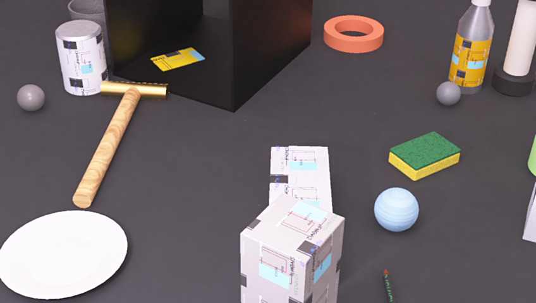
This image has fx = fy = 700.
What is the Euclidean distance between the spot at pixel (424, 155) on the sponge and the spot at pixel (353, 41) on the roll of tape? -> It comes to 14.7 inches.
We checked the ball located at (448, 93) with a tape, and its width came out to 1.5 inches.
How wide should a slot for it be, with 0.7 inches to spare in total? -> That comes to 2.2 inches.
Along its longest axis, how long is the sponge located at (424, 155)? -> 3.7 inches end to end.
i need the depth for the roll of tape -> Depth: 51.4 inches.
